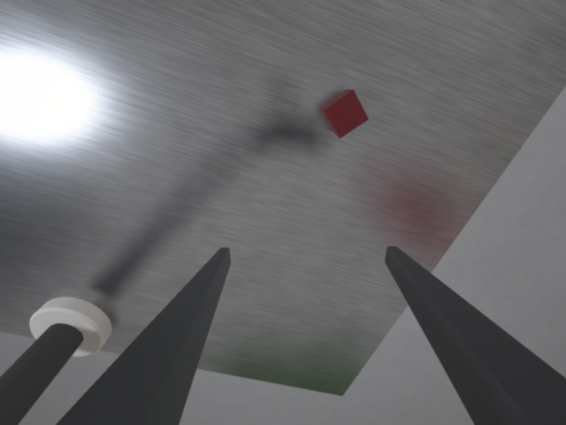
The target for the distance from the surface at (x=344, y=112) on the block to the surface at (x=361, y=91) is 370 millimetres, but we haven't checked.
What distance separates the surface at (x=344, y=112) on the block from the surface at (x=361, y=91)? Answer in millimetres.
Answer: My estimate is 37mm.
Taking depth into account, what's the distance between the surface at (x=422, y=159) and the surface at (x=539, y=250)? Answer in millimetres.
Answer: 1715mm or so.
